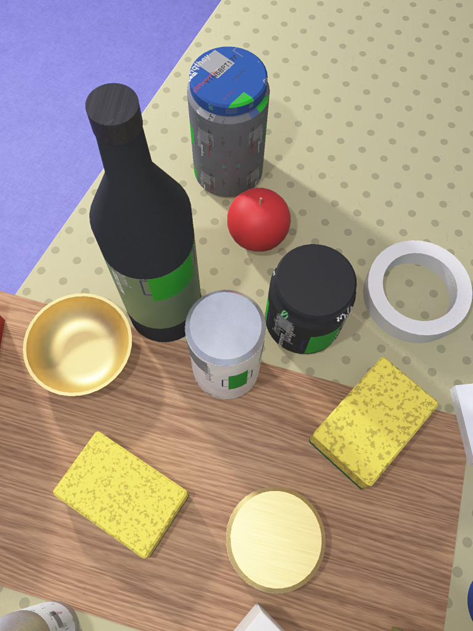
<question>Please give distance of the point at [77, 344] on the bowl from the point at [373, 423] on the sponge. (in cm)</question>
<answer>29.8</answer>
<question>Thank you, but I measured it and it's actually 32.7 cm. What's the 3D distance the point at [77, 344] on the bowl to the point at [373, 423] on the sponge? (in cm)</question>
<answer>32.7</answer>
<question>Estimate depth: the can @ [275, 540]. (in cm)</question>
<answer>54.2</answer>
